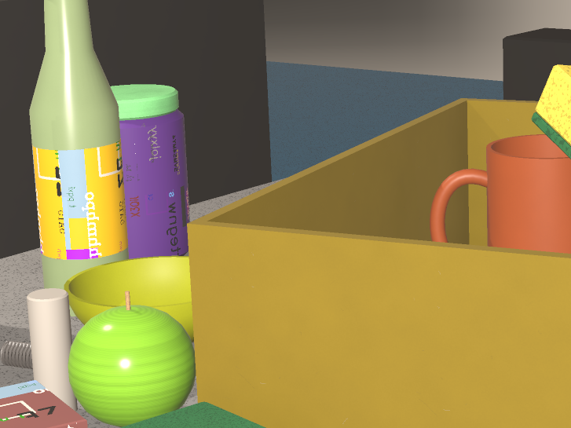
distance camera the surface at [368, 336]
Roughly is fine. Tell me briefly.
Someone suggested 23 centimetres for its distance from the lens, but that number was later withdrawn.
Approximately 75 centimetres.

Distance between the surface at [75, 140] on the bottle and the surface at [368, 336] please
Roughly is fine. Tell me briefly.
About 33 centimetres apart.

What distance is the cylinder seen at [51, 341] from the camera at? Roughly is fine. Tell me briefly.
Estimated at 84 centimetres.

